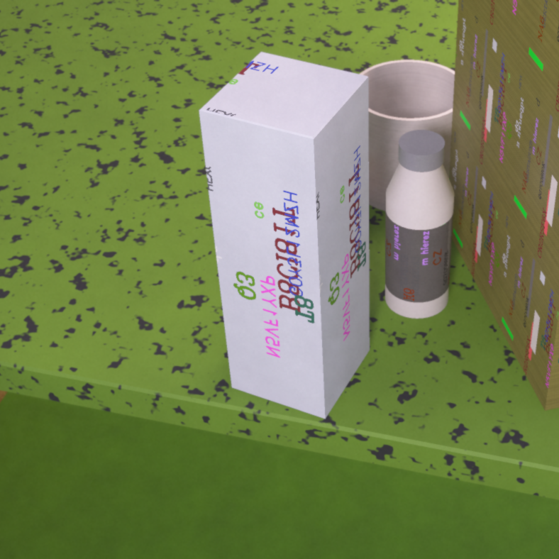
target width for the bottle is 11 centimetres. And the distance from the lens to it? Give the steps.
Real size ≈ 4.5 cm
Opposite edges: (385, 223), (452, 225)
Apparent size = √((452 − 385)² + (225 − 223)²) = 67 px
Focal length ≈ 1120 px
Depth = focal length × real size ÷ apparent size = 1120 × 4.5 ÷ 67 = 75.2 cm
